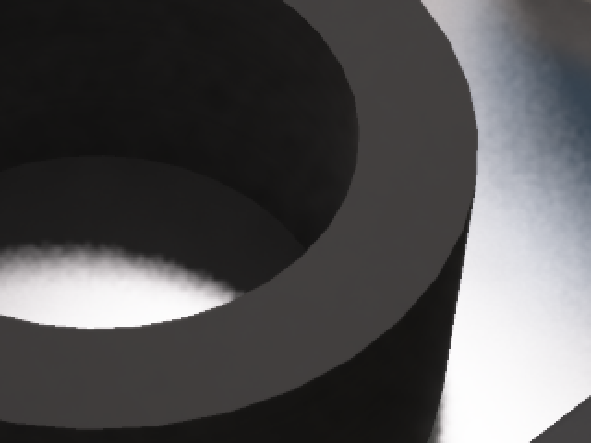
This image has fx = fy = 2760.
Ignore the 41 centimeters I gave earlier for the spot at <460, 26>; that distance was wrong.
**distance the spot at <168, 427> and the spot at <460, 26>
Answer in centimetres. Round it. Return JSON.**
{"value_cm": 14}

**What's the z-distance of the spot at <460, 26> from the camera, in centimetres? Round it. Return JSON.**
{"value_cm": 48}

